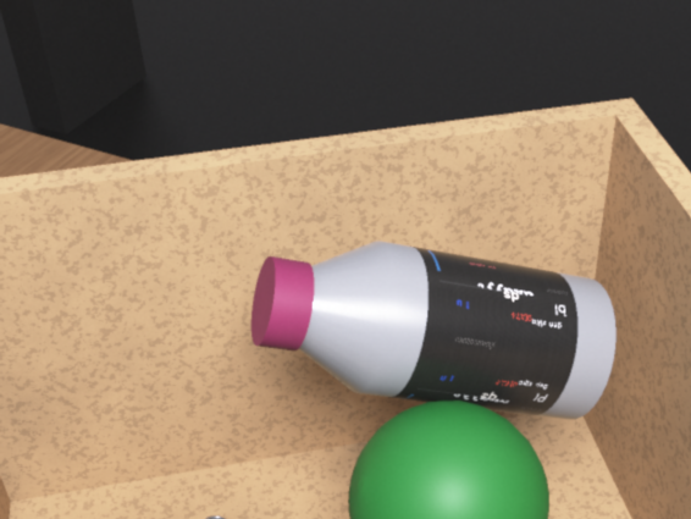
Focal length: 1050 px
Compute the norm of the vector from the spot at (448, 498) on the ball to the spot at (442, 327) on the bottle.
approx 55 millimeters
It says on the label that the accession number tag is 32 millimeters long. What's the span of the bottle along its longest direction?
Looks like 124 millimeters.
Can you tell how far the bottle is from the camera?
Approximately 340 millimeters.
